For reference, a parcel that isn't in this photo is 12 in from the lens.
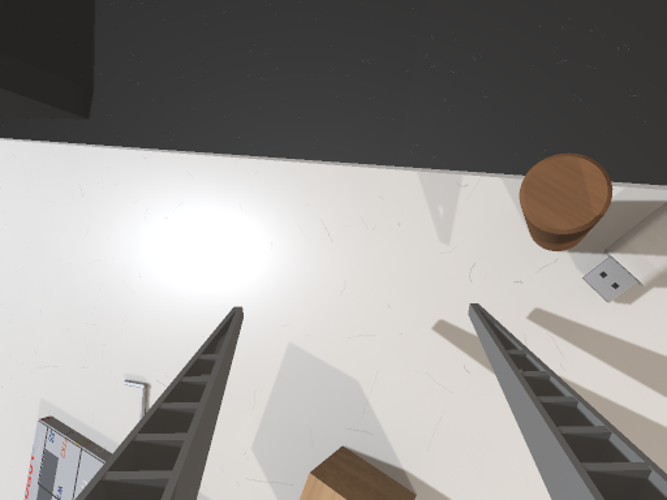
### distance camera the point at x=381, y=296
7.7 in.

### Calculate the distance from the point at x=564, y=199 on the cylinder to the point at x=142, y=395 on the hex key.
10.2 in.

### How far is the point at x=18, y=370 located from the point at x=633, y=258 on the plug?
16.1 in.

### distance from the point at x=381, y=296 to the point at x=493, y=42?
35.6 in.

